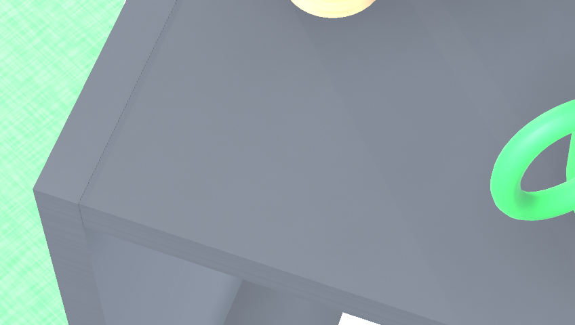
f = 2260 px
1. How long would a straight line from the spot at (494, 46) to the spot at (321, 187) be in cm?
~8.7 centimeters
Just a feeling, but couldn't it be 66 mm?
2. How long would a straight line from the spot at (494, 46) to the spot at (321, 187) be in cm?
~8.7 centimeters
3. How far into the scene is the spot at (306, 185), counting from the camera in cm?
~81 centimeters
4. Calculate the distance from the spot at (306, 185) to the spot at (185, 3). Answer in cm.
~9.1 centimeters
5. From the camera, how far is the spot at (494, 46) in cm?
~83.7 centimeters
